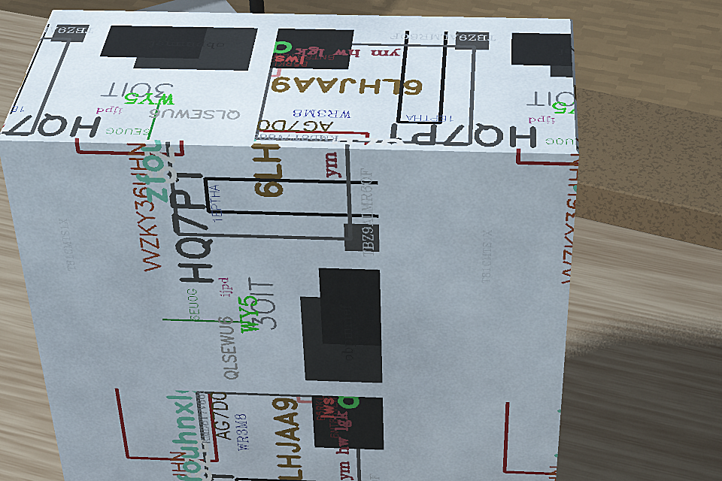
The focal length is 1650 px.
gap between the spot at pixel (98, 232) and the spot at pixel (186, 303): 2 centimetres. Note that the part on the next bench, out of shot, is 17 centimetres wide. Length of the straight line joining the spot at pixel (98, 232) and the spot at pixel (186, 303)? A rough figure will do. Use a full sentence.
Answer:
Measured in 3D, the distance from the spot at pixel (98, 232) to the spot at pixel (186, 303) is 2 centimetres.
